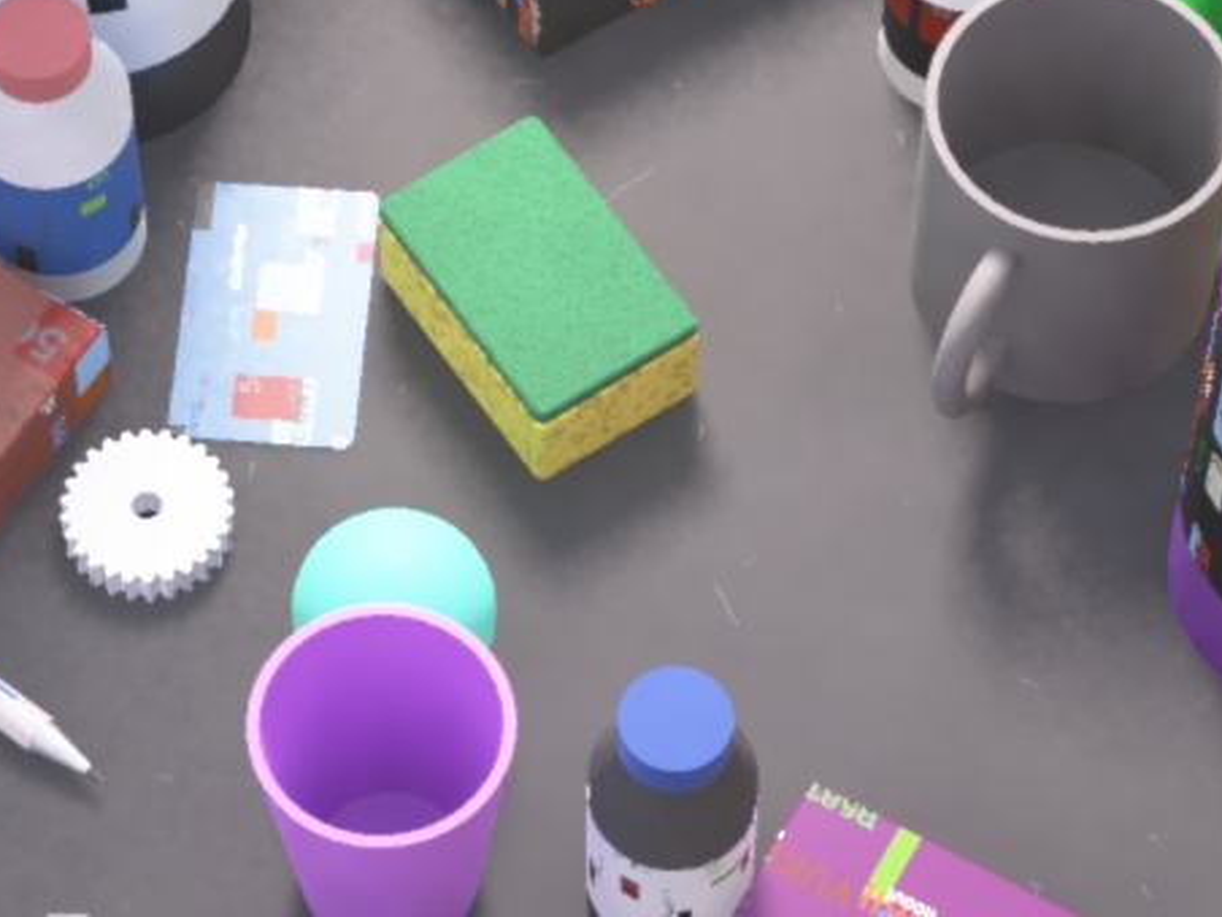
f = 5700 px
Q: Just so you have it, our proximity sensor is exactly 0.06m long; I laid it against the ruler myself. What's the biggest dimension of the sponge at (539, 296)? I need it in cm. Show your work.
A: Depth ≈ 164.1 cm
Edge pixels: (442, 169), (635, 422)
Size in the image = √((635 − 442)² + (422 − 169)²) = 318 px
Physical size = depth × size in the image ÷ focal length = 164.1 × 318 ÷ 5700 = 9.2 cm
